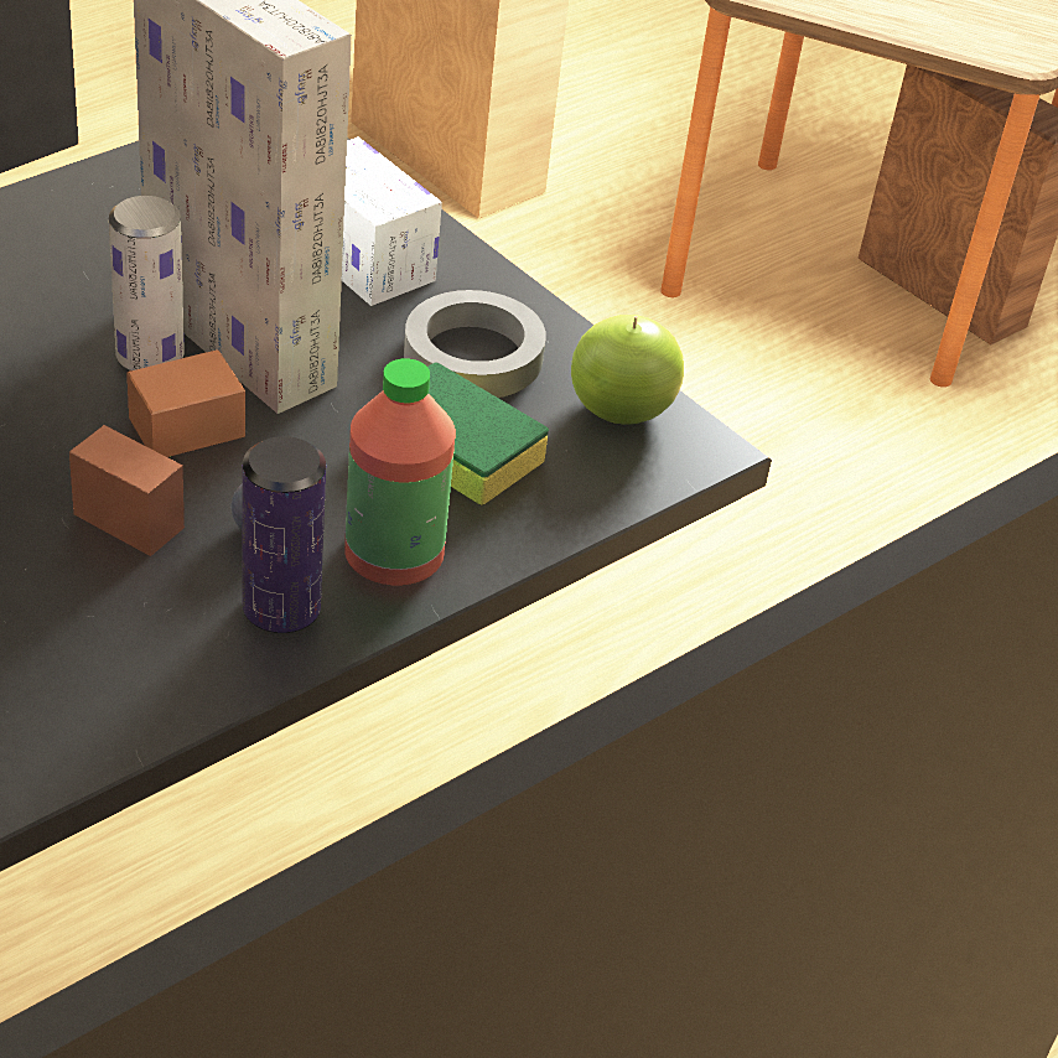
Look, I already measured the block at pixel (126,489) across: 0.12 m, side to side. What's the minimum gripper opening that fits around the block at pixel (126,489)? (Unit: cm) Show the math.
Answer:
True span ≈ 12.0 cm, as given
So the width is 12.0 cm.
